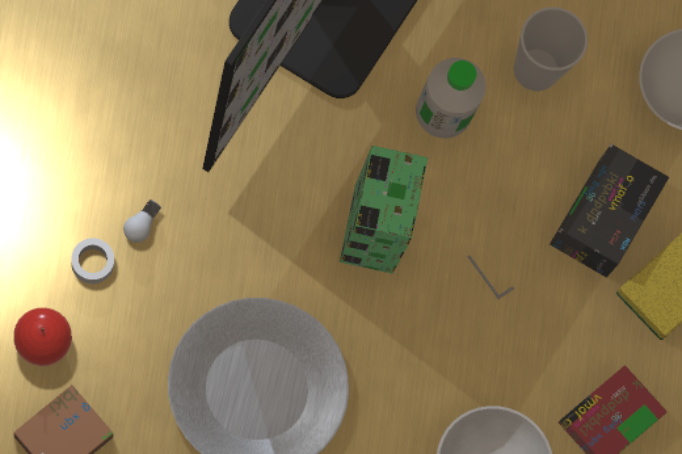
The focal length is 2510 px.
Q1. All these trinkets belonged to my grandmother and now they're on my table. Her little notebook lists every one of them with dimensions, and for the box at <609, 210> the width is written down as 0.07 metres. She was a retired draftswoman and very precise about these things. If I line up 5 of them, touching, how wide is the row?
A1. 0.35 metres.

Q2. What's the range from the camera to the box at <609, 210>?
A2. Approximately 2.6 metres.

